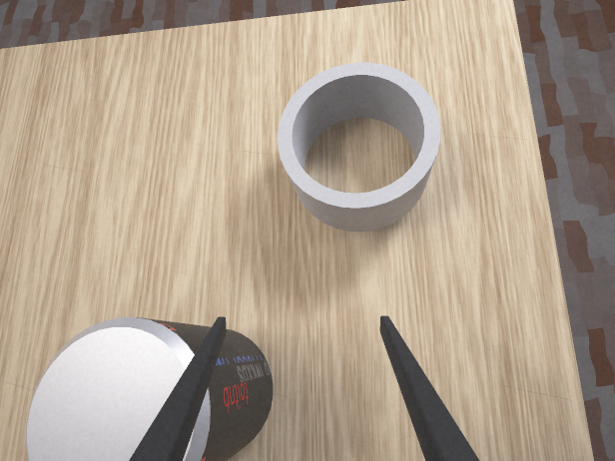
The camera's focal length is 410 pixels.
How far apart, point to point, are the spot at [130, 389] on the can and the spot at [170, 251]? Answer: About 0.143 meters.
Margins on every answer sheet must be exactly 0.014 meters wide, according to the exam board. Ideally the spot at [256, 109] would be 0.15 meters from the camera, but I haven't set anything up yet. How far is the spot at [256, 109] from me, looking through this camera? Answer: About 0.306 meters.
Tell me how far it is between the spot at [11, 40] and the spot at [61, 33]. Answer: About 0.196 meters.
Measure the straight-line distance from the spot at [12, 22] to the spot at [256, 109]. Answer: About 1.707 meters.
